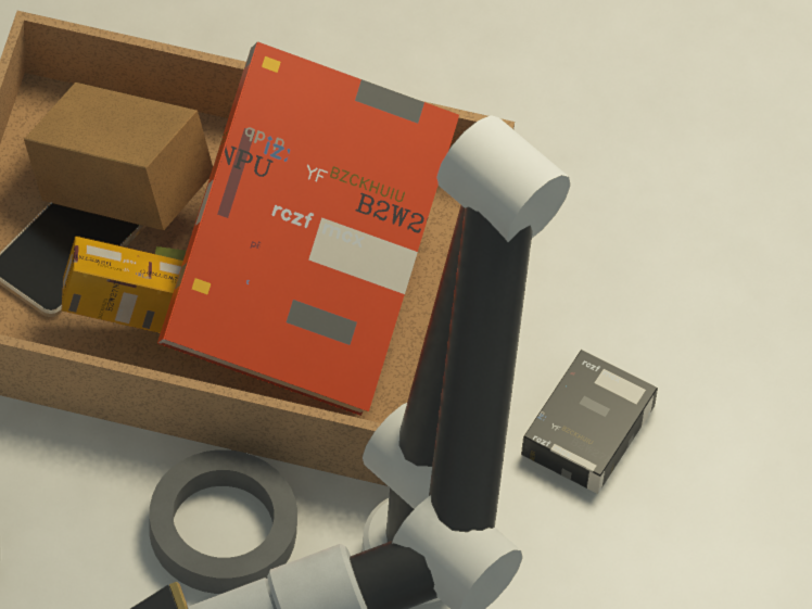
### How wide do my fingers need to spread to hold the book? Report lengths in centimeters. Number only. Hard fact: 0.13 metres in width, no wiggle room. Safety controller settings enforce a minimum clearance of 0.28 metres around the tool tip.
13

